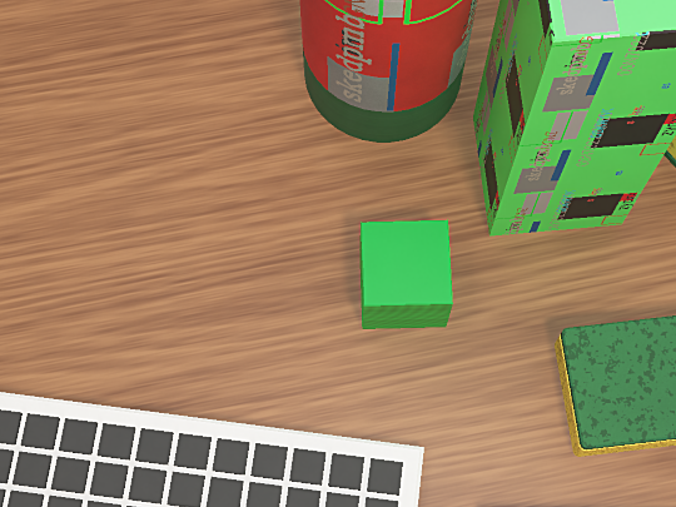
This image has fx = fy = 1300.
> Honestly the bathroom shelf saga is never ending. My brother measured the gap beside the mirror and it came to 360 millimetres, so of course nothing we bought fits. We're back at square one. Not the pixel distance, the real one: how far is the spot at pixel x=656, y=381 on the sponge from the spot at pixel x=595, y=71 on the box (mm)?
roughly 193 millimetres
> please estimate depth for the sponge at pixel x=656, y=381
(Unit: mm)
roughly 638 millimetres
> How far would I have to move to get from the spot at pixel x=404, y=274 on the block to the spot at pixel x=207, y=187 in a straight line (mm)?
roughly 129 millimetres
